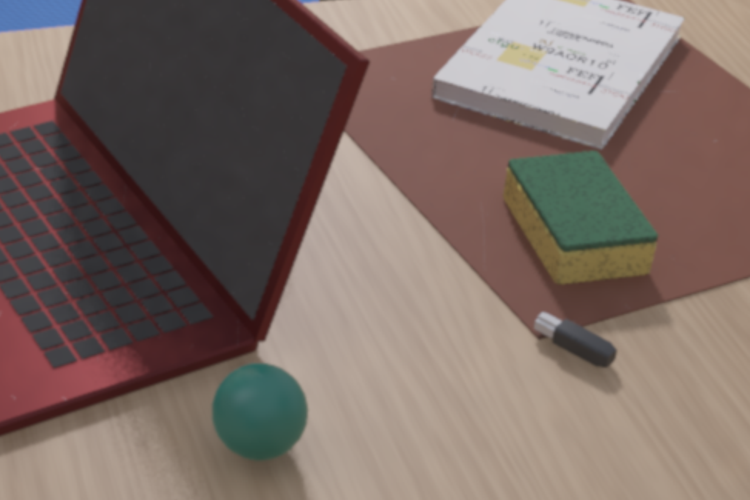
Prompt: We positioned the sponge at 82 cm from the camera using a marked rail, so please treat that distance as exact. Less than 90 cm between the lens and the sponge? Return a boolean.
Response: True

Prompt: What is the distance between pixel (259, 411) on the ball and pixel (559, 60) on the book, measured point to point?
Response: It comes to 39.8 cm.

